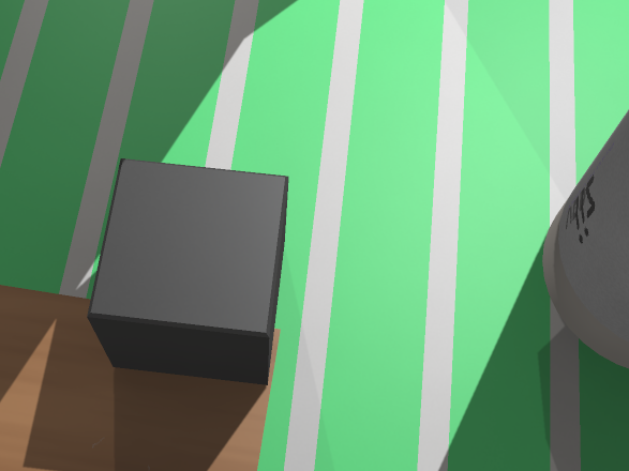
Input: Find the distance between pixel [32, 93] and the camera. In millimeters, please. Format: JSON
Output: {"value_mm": 269}
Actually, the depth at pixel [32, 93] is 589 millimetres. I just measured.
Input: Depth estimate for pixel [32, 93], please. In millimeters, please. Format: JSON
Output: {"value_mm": 589}
